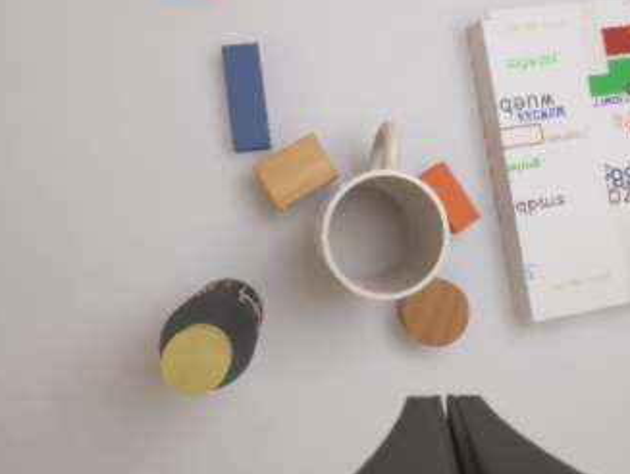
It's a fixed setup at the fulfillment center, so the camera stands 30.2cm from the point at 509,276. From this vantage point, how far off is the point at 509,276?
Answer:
30.2cm
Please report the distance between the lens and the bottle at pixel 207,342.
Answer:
20cm
